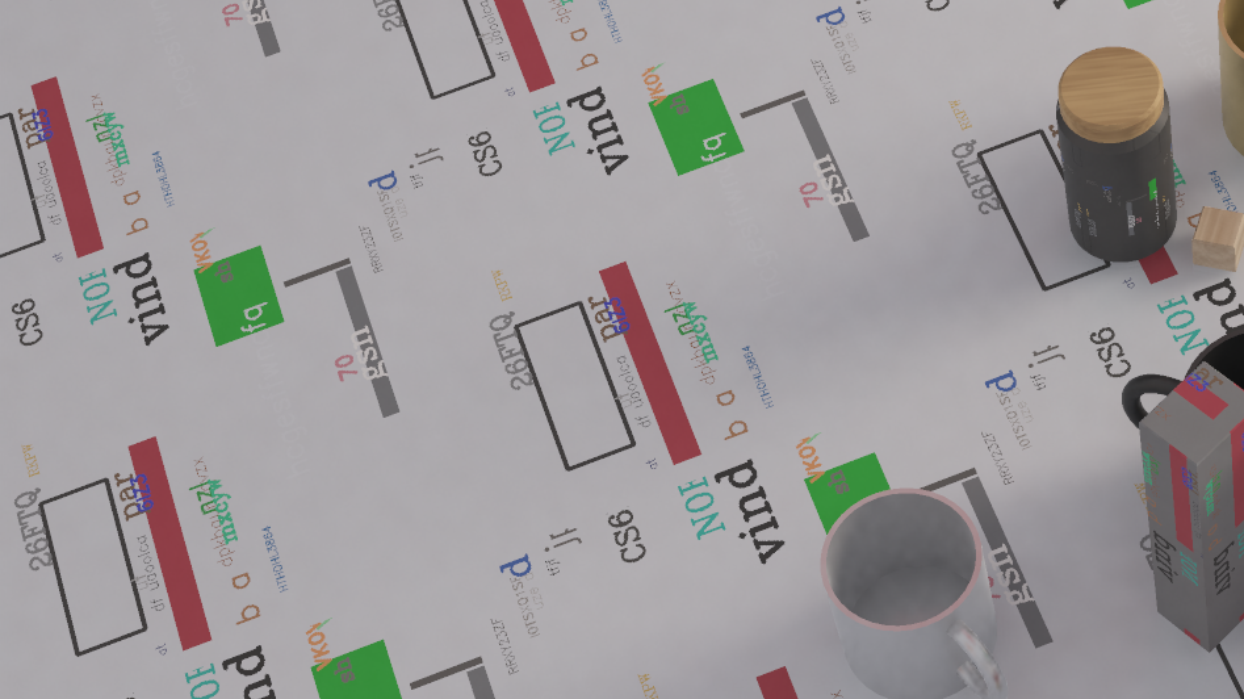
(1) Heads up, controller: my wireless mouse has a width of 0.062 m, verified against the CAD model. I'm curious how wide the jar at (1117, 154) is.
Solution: about 0.06 m
